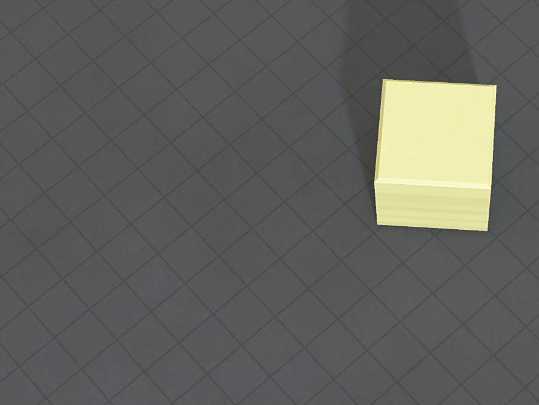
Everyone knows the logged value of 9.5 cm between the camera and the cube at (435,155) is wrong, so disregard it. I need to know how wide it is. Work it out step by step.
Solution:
Depth ~ 38.2 cm
Opposite edges: (376, 151), (492, 158)
Apparent size = sqrt((492 - 376)**2 + (158 - 151)**2) = 116 px
Focal length ~ 1630 px
Physical size = depth * apparent size / focal length = 38.2 * 116 / 1630 = 2.7 cm
